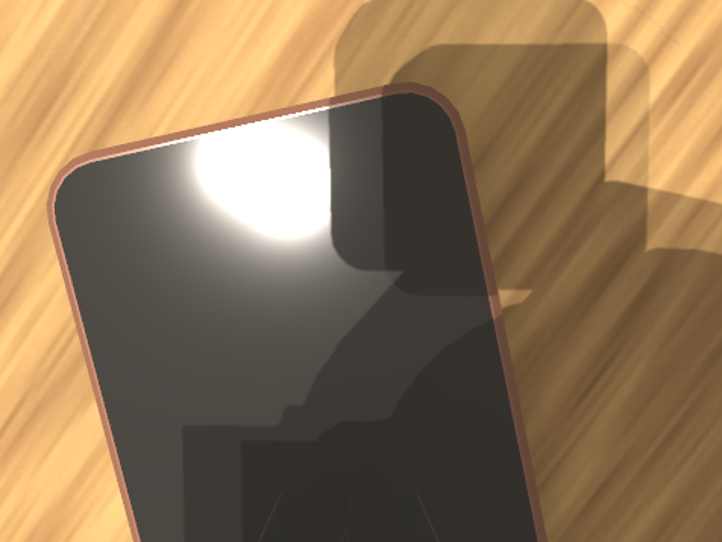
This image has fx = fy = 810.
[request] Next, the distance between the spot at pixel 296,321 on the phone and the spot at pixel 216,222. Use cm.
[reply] About 2.2 cm apart.
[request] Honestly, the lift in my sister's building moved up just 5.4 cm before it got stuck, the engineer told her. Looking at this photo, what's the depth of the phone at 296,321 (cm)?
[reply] Depth: 14.3 cm.
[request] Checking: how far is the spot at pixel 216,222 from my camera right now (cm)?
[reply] Estimated at 14.1 cm.
